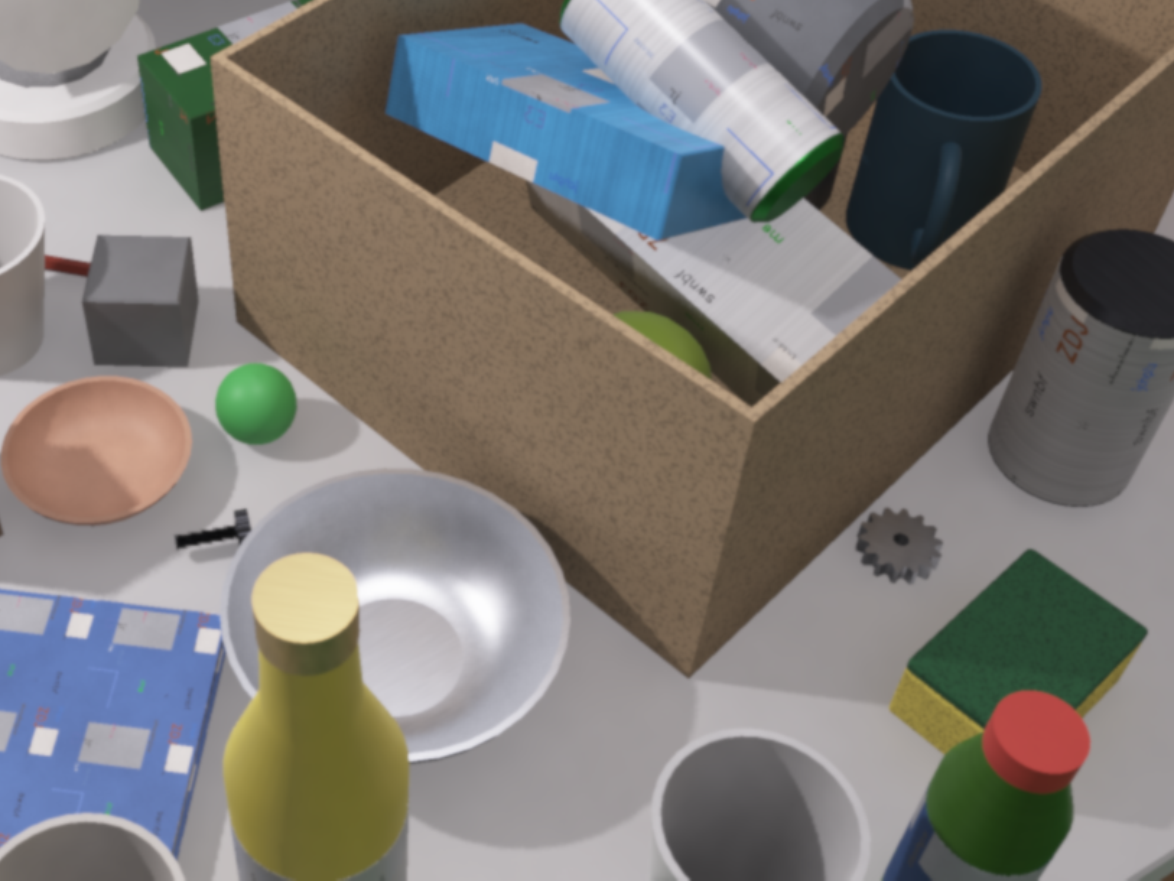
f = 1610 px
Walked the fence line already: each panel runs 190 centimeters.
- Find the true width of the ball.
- 3.8 centimeters
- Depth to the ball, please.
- 76.1 centimeters
